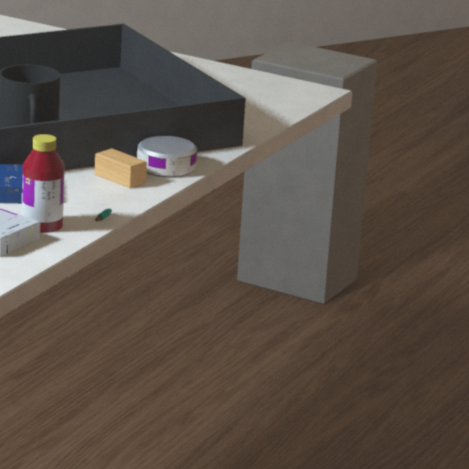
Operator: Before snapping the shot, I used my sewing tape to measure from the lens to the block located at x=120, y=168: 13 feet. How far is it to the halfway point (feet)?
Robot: 6.5 feet
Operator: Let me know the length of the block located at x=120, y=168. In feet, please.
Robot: approx. 0.3 feet
